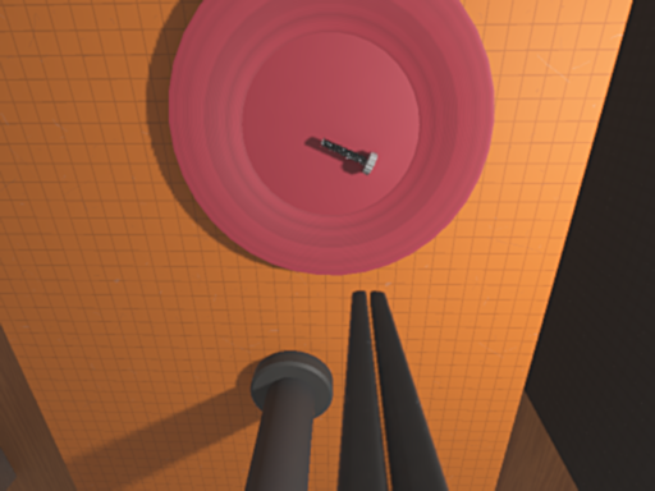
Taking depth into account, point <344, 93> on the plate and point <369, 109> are 22 millimeters apart.
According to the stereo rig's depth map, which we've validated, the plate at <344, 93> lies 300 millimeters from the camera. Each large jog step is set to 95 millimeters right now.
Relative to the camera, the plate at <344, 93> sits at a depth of 300 millimeters.
